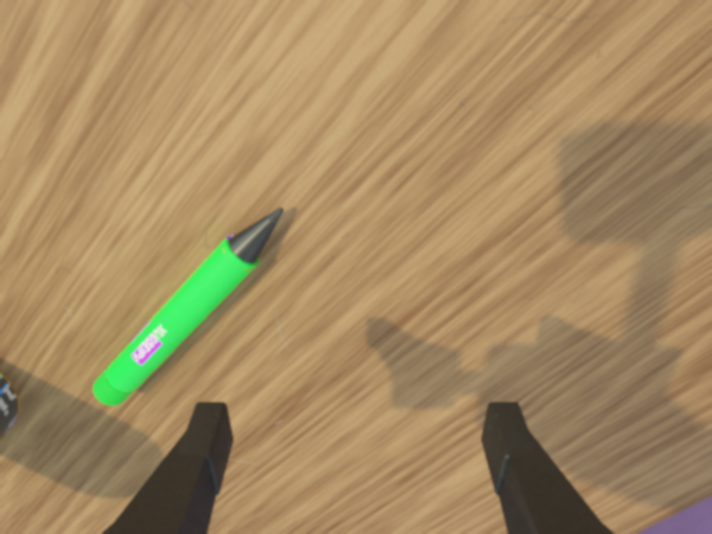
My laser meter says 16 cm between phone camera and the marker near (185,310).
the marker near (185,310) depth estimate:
16 cm.
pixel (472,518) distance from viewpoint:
24.7 cm.
